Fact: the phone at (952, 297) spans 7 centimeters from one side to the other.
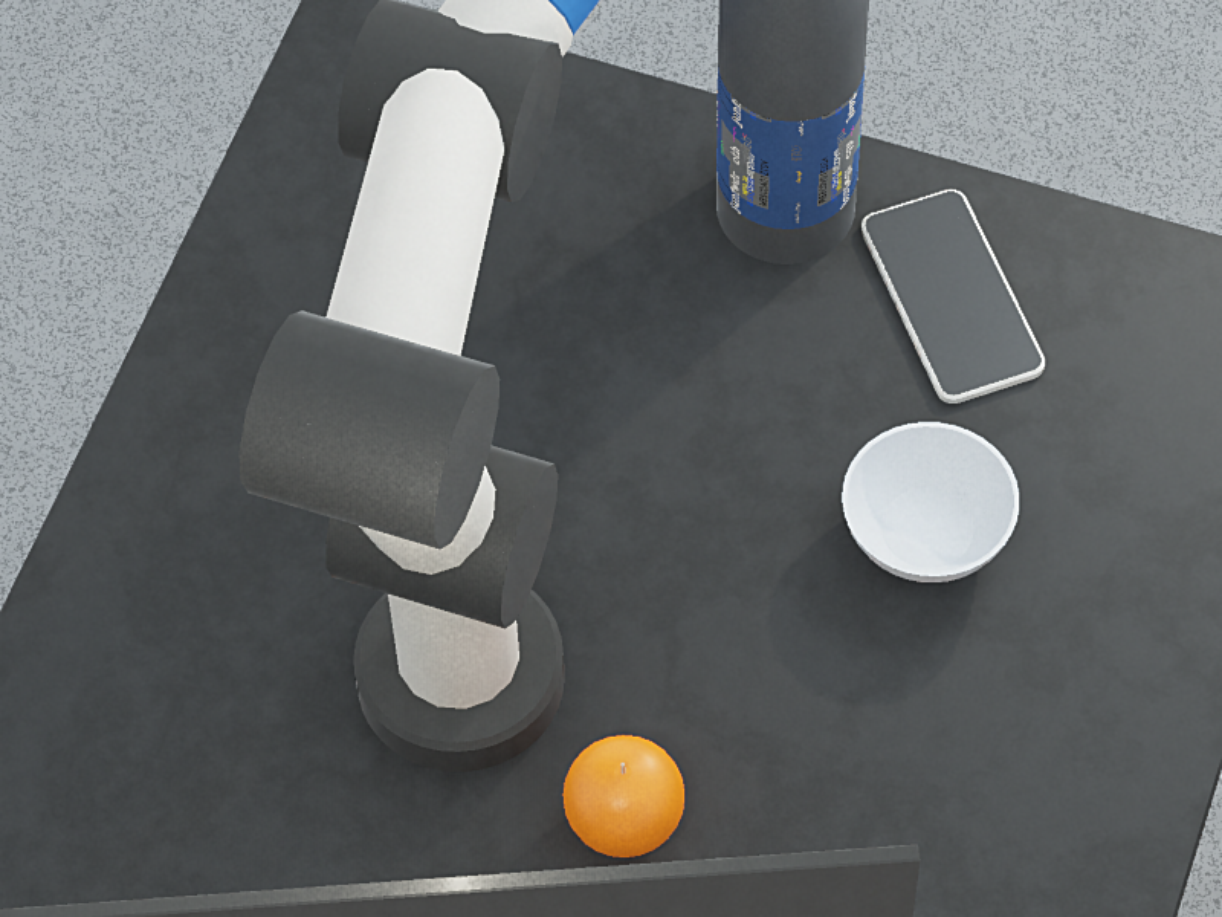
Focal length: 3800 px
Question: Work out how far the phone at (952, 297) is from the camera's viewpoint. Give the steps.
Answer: True size ≈ 7.0 cm (as stated)
Edge pixels: (903, 319), (1001, 272)
Size in pixels = √((1001 − 903)² + (319 − 272)²) = 109 px
Depth = focal length × true size ÷ size in pixels = 3800 × 7.0 ÷ 109 = 244.0 cm
